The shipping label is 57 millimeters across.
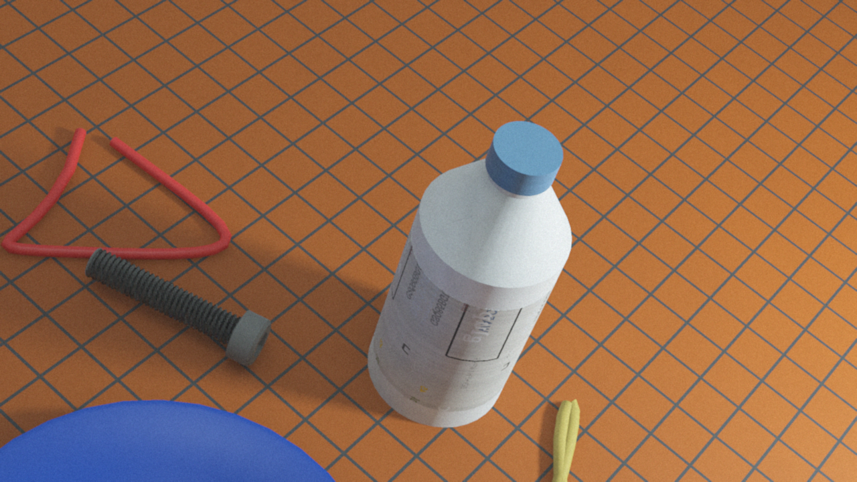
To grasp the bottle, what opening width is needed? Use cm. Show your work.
Depth ≈ 62.8 cm
Opposite edges: (404, 247), (547, 299)
Size in pixels = sqrt((547 - 404)^2 + (299 - 247)^2) = 152 px
Focal length ≈ 1420 px
Actual size = depth * size in pixels / focal length = 62.8 * 152 / 1420 = 6.7 cm
